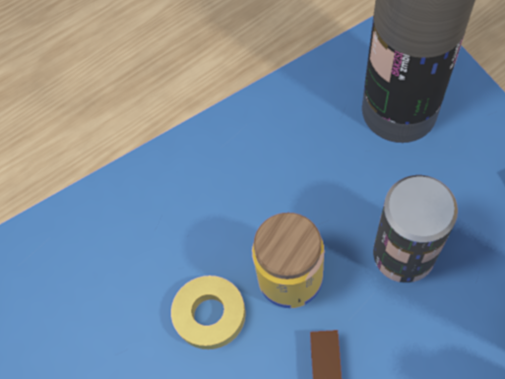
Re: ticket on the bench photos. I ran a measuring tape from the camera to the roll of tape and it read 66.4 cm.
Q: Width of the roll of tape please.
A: 7 cm.
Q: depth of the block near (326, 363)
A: 64.4 cm.
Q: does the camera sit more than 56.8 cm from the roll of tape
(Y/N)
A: Y.
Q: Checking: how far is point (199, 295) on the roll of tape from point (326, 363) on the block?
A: 14.2 cm.
